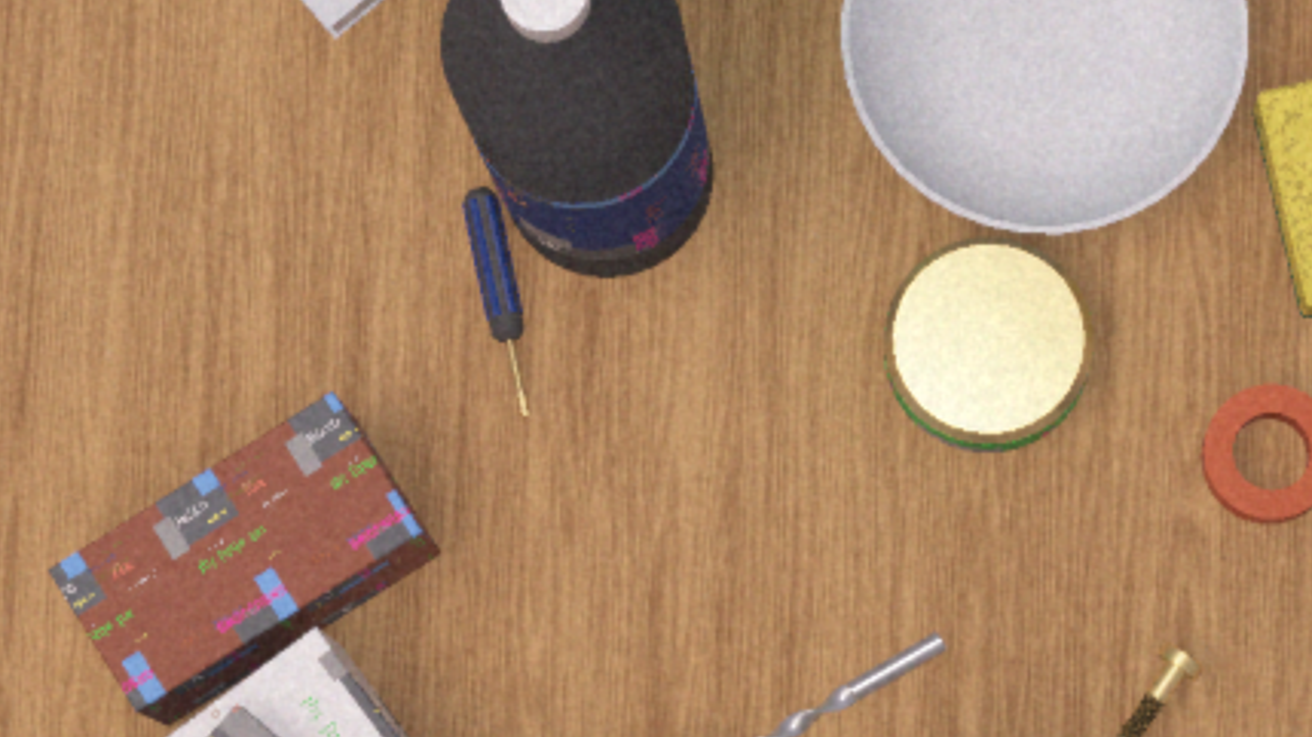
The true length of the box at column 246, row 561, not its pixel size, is 13 cm.
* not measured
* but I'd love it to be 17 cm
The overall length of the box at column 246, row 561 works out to 13 cm.
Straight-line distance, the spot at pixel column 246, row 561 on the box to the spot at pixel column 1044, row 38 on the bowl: 40 cm.
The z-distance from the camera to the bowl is 180 cm.
